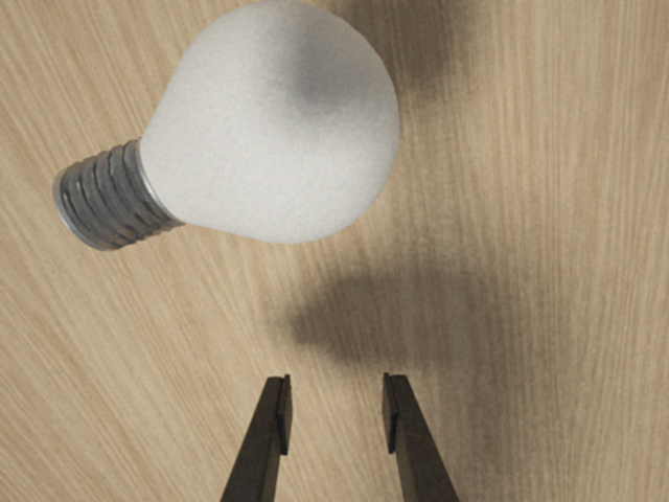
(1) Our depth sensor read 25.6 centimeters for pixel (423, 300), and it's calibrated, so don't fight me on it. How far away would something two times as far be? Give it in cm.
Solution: 51.2
